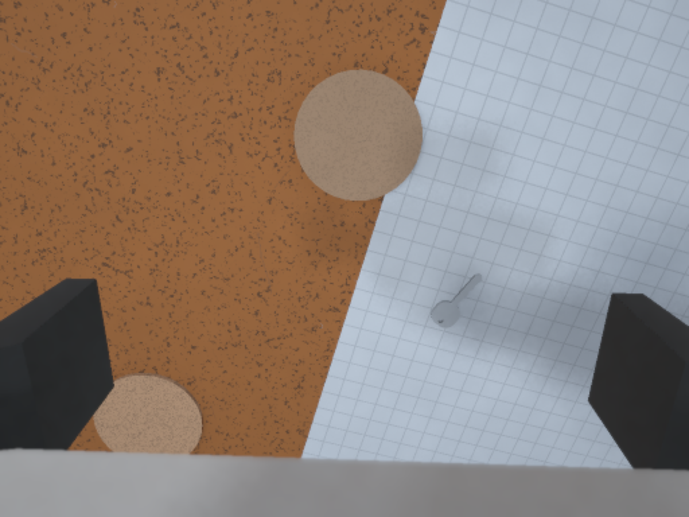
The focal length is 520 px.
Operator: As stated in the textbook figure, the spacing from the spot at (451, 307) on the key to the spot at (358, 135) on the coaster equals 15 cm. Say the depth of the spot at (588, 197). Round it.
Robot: ~38 cm
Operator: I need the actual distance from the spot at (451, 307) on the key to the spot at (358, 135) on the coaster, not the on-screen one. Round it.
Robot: 15 cm
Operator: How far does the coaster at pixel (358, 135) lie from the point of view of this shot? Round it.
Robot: ~36 cm
